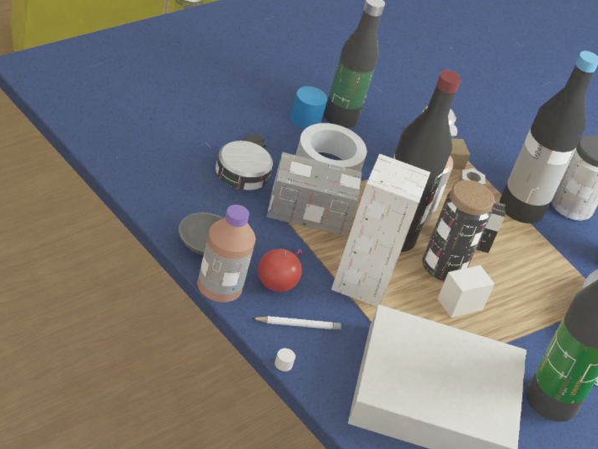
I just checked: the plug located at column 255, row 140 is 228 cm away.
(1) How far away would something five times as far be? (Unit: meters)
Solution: 11.4 m
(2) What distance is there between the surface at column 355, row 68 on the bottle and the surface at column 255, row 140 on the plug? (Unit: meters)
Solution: 0.23 m
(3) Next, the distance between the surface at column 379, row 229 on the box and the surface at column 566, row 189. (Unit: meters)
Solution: 0.52 m
